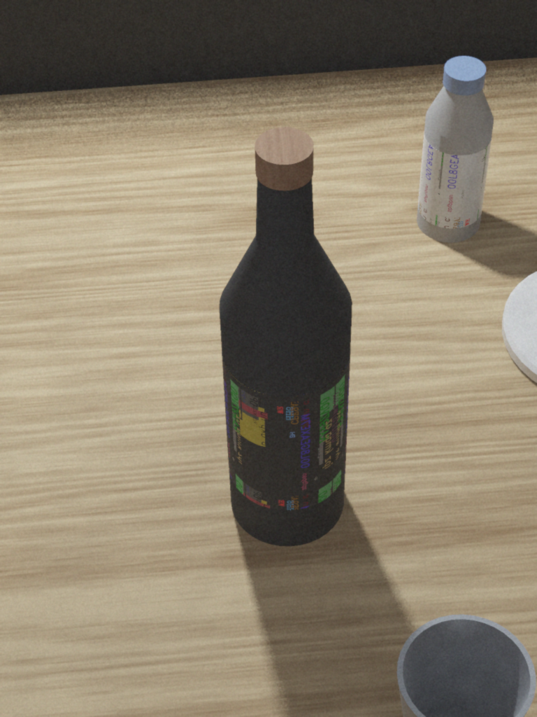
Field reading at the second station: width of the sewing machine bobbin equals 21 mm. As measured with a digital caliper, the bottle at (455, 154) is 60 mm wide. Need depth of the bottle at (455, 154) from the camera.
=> approx. 1233 mm
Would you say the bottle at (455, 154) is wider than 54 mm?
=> yes
